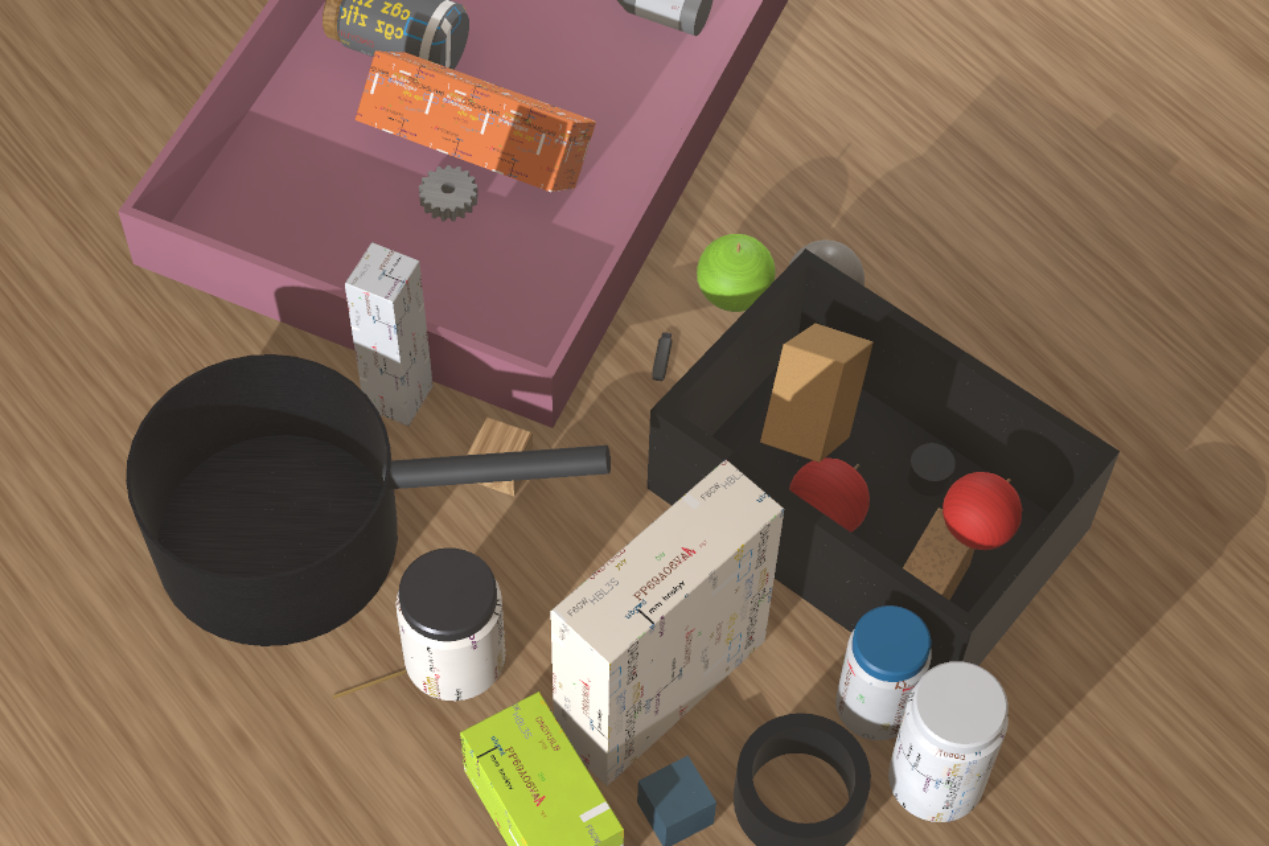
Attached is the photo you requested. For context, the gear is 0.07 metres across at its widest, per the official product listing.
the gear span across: 0.07 metres.
